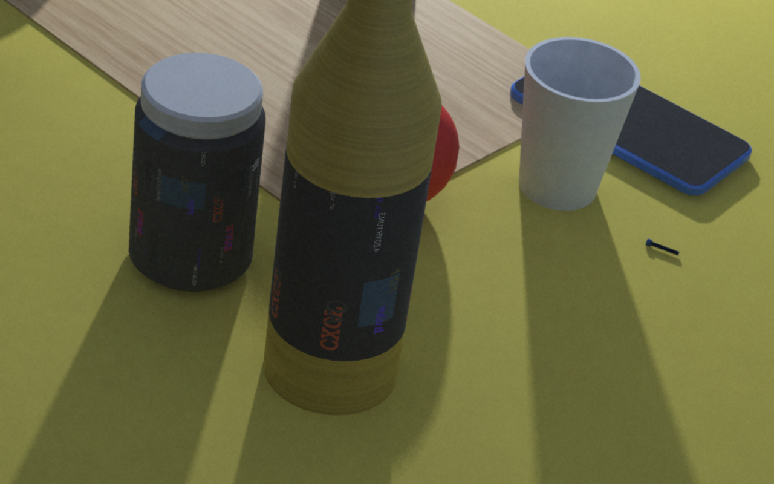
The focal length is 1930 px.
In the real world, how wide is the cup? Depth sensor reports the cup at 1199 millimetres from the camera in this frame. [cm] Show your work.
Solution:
Depth ≈ 119.9 cm (your figure)
Opposite edges: (522, 121), (622, 126)
Apparent size = √((622 - 522)² + (126 - 121)²) = 100 px
Physical size = depth · apparent size / focal length = 119.9 · 100 / 1930 = 6.2 cm
